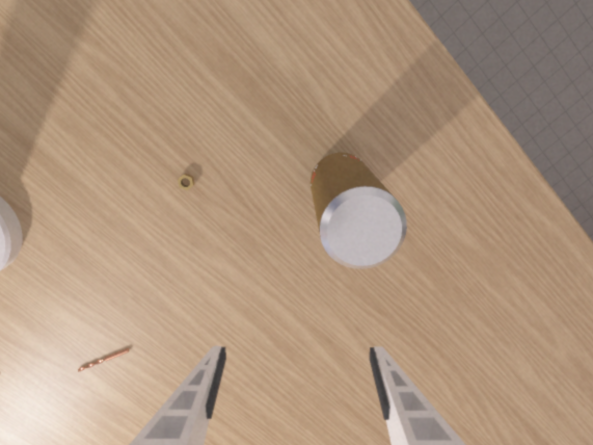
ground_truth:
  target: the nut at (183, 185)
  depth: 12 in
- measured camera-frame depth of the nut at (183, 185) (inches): 12
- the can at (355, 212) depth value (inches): 8
